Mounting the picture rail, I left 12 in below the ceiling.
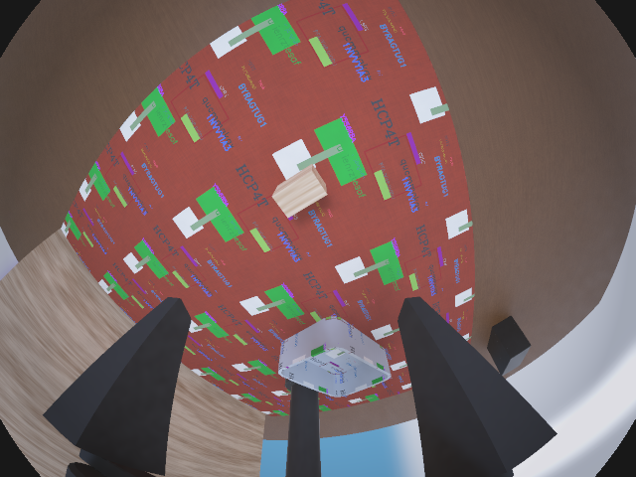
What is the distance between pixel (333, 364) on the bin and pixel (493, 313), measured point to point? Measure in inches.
70.2 in
